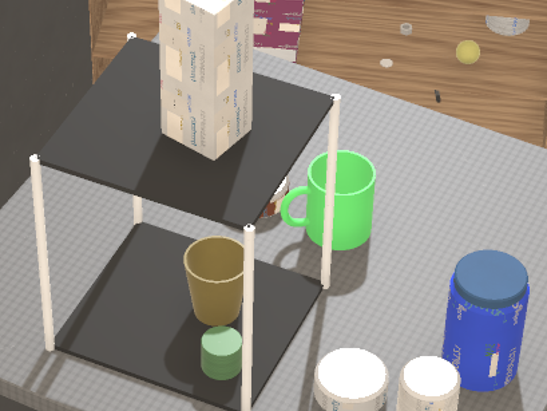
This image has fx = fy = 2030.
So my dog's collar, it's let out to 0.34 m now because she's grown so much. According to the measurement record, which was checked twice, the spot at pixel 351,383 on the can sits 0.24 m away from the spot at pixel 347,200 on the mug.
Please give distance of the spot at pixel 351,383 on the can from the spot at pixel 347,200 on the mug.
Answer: 0.24 m
